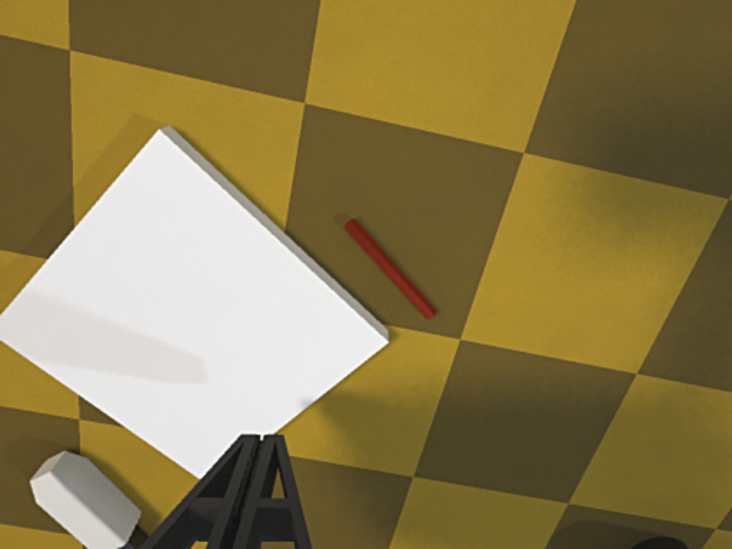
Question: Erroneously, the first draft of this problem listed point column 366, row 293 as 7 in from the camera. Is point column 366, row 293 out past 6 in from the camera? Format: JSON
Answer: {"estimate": false}

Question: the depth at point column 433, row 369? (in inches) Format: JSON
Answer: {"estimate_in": 5}

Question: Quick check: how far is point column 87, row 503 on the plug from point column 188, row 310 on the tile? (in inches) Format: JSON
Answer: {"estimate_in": 3}

